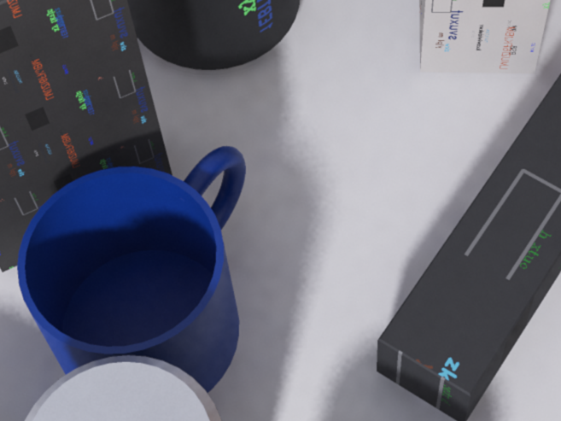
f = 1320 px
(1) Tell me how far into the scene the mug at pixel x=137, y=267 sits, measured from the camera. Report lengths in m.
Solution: 0.611 meters
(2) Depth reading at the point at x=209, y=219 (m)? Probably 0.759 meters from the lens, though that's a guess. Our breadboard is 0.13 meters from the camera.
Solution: 0.536 meters
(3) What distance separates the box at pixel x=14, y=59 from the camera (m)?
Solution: 0.492 meters
